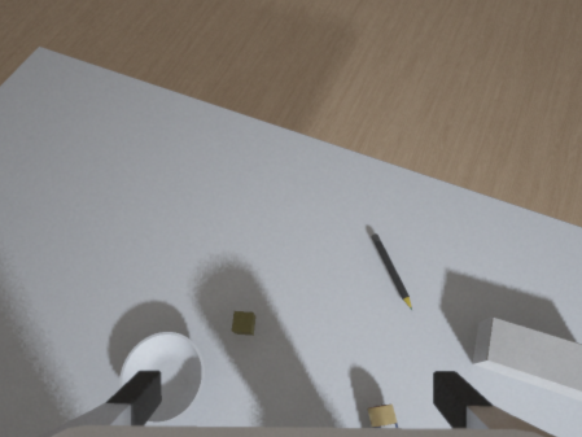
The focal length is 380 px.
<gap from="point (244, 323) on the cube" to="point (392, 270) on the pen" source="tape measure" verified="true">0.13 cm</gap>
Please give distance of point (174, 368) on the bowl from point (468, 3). 232.2 cm
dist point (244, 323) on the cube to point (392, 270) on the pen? That 0.13 cm doesn't fit this picture. I'd estimate 18.4 cm.
